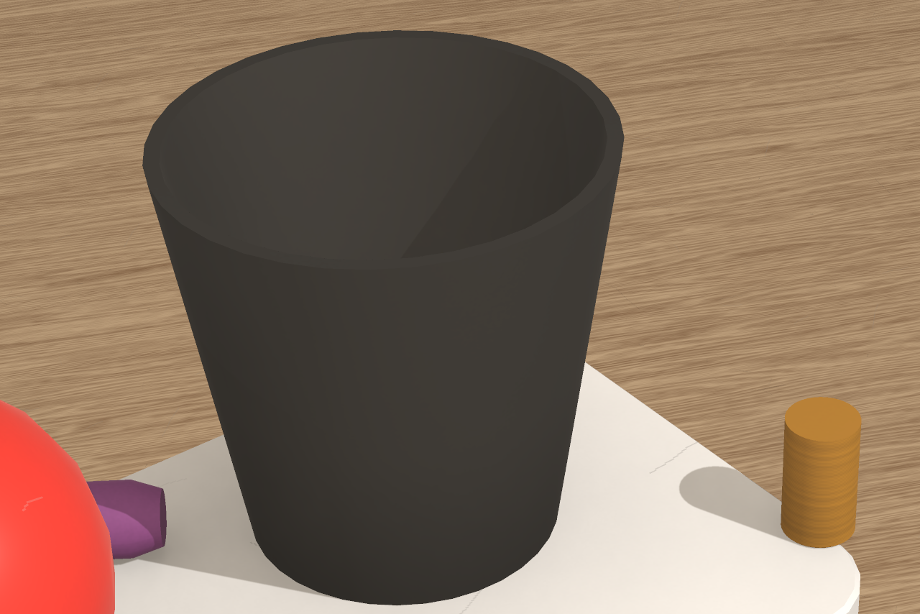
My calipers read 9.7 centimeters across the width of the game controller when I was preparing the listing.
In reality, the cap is 1.4 centimeters wide.
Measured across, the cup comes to 7.5 centimeters.
